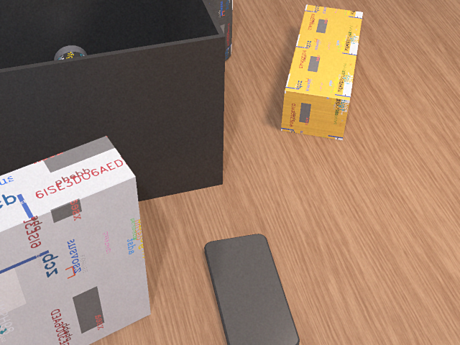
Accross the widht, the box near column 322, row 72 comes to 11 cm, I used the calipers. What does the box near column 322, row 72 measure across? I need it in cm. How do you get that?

True size ≈ 11.0 cm (as stated)
No estimate is needed, so the answer is 11.0 cm.
